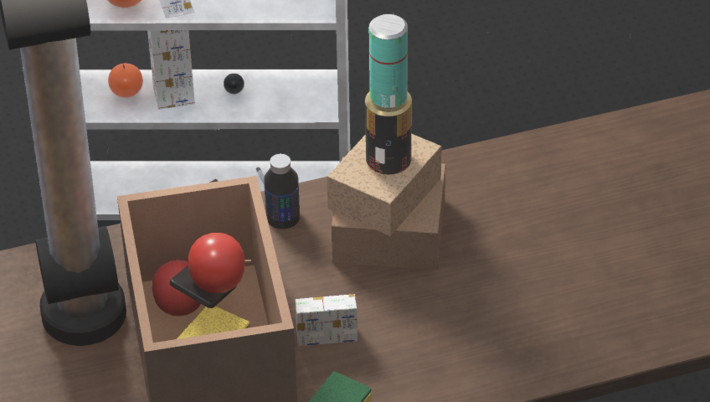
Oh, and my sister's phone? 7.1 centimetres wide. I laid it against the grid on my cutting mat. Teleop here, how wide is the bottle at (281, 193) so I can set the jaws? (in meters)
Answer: 0.05 metres.
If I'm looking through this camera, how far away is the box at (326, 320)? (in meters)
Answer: 3.12 metres.
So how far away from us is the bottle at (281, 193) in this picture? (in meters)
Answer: 3.27 metres.
